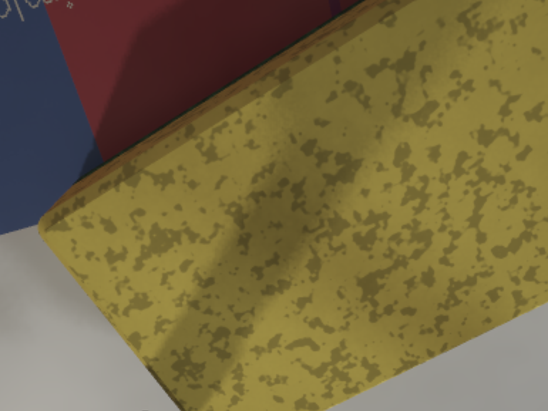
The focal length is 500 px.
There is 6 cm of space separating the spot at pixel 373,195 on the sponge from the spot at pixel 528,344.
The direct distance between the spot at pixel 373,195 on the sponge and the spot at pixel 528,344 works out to 6 cm.
